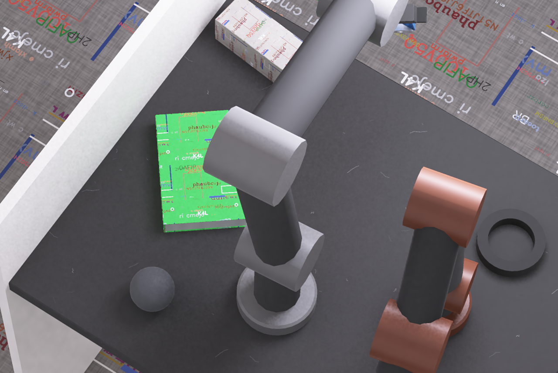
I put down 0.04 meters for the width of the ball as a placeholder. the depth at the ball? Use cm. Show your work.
Physical size ~ 7.0 cm
Endpoints: (130, 289), (174, 289)
Size in pixels = 174 - 130 = 44 px
Focal length ~ 2380 px
Depth = focal length * physical size / size in pixels = 2380 * 7.0 / 44 = 378.6 cm
